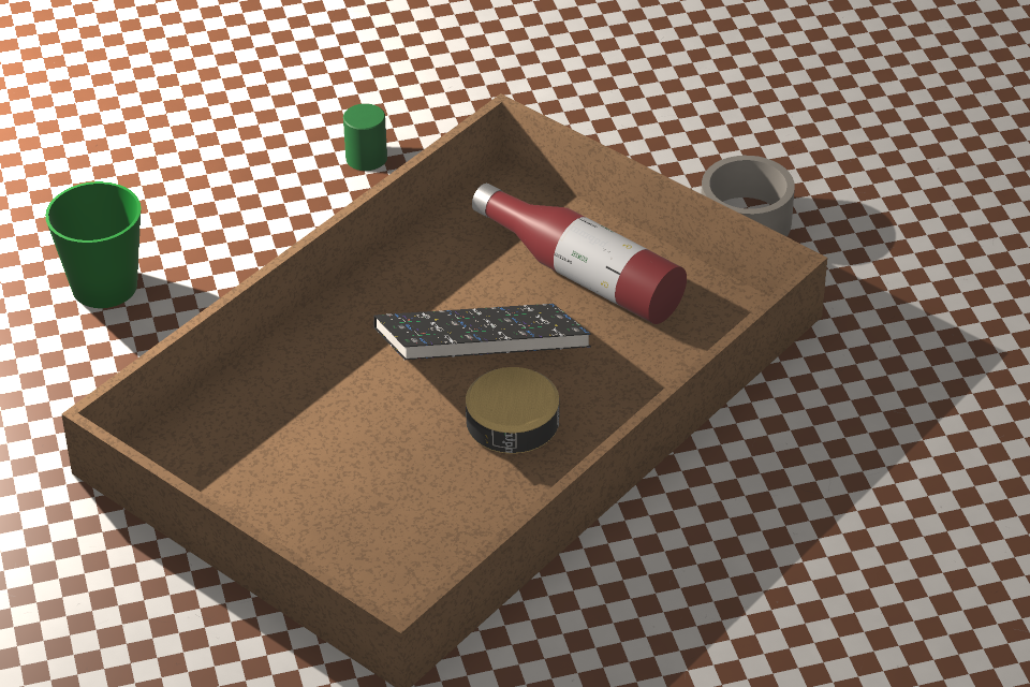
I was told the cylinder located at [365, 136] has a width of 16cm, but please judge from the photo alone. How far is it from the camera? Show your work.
True span ≈ 4.1 cm
Endpoints: (345, 138), (386, 135)
Span in the image = √((386 - 345)² + (138 - 135)²) = 41 px
Focal length ≈ 2610 px
Depth = focal length · true span / span in the image = 2610 · 4.1 / 41 = 261.0 cm
